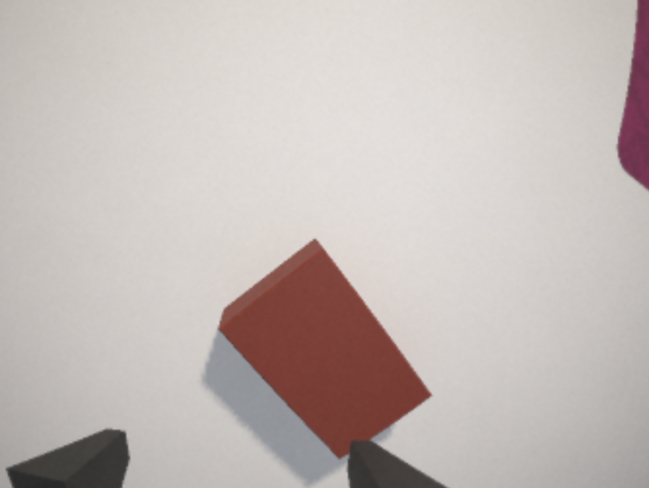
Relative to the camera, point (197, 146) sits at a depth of 17.9 cm.
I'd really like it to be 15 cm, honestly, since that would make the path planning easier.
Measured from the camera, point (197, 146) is 17.9 cm away.
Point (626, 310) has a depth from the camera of 23.1 cm.
